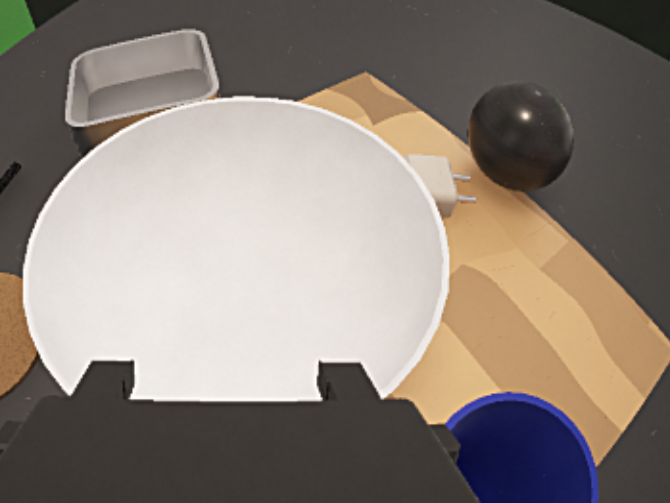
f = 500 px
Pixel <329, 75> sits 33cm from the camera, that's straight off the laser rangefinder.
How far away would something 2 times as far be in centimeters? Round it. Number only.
66
